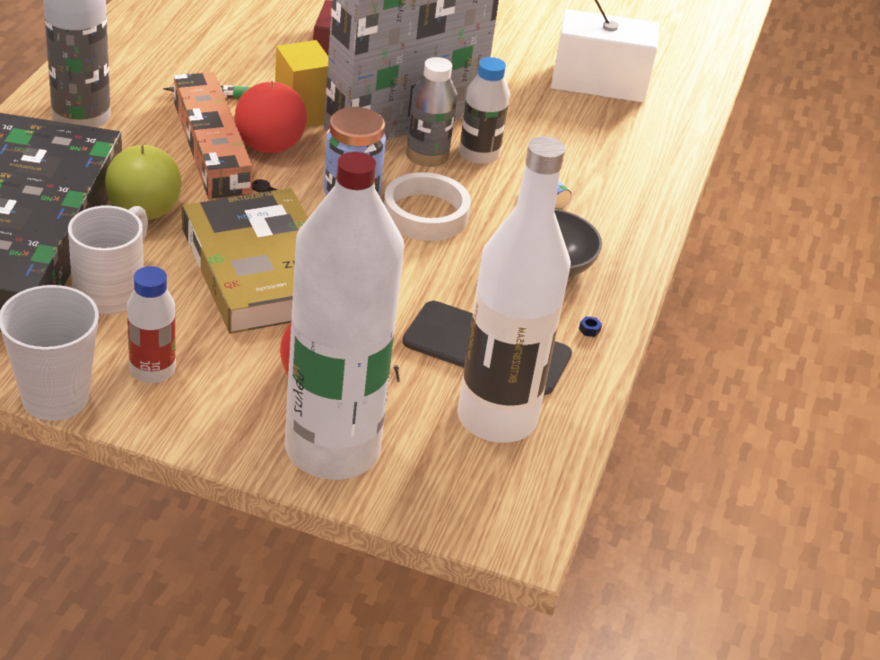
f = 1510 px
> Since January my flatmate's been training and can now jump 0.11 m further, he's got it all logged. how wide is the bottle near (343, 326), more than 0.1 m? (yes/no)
no
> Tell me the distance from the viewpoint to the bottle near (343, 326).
The camera sees the bottle near (343, 326) at a depth of 1.23 m.
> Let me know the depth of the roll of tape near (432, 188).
Along the camera's viewing axis, the roll of tape near (432, 188) is 1.68 m out.
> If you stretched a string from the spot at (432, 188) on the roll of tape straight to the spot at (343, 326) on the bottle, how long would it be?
The straight-line distance between the spot at (432, 188) on the roll of tape and the spot at (343, 326) on the bottle is 0.49 m.
